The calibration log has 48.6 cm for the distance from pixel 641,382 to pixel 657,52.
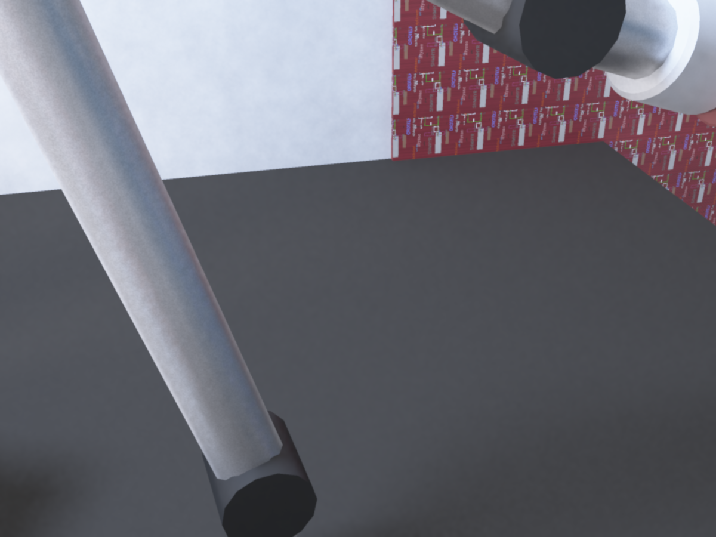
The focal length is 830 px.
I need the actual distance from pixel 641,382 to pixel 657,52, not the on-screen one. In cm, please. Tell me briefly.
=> Using the given value, 48.6 centimeters.
